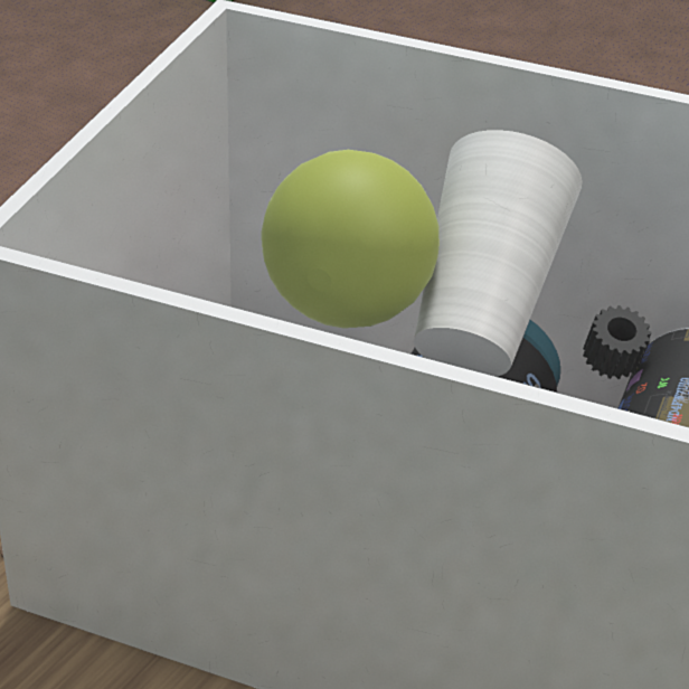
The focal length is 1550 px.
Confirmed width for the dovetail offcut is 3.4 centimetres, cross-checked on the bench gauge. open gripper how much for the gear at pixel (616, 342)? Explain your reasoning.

Depth ≈ 76.1 cm
Edge pixels: (590, 331), (643, 354)
Span in pixels = √((643 - 590)² + (354 - 331)²) = 58 px
True span = depth · span in pixels / focal length = 76.1 · 58 / 1550 = 2.8 cm
